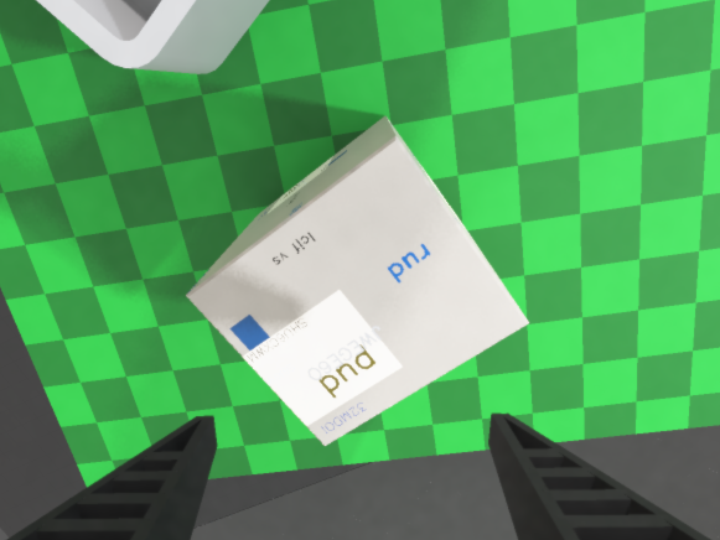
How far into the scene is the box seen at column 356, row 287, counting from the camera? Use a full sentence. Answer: Measured from the camera, the box seen at column 356, row 287 is 13.3 cm away.
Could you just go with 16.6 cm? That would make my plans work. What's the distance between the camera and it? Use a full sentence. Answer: The distance from the camera to the box seen at column 356, row 287 is 13.3 cm.
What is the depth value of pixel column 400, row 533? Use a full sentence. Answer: Measured from the camera, pixel column 400, row 533 is 115 cm away.
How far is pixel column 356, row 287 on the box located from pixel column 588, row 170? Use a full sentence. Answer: The vector from pixel column 356, row 287 on the box to pixel column 588, row 170 has a length of 13.9 cm.
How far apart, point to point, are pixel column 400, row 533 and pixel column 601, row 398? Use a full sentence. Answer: In the real scene, pixel column 400, row 533 and pixel column 601, row 398 are separated by 104.7 cm, point to point.
